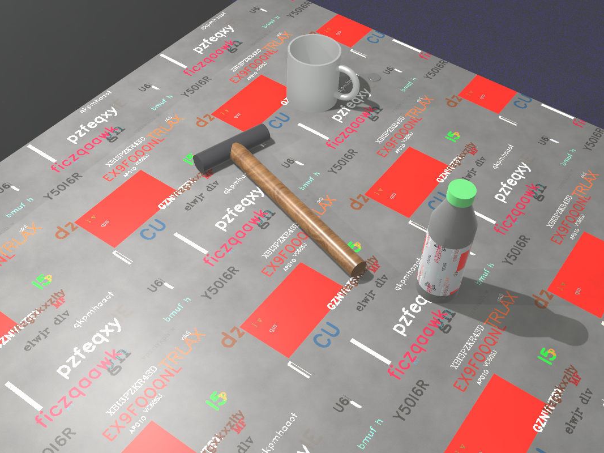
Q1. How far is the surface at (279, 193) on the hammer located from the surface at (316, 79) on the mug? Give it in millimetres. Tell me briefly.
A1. I get 199 mm.

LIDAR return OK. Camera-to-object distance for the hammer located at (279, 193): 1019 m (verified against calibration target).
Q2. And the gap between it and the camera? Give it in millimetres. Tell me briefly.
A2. Roughly 1019 mm. The 1019 m figure must have the wrong number or unit.

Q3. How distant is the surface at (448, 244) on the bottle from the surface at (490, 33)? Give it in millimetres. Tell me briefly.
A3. approx 1806 mm

